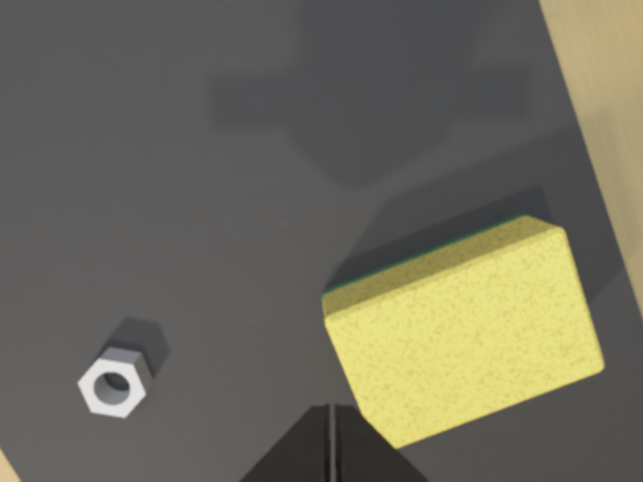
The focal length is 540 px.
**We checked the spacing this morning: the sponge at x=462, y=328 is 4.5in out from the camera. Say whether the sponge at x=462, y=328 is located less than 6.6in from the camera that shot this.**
yes

